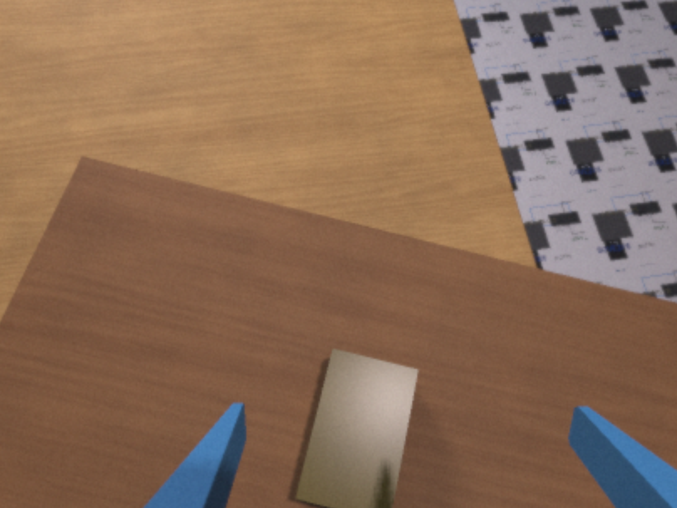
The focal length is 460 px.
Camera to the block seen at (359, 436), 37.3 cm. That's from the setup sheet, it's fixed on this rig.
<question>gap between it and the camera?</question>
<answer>37.3 cm</answer>
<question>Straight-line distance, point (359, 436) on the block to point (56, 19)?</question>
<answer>Roughly 60.2 cm</answer>
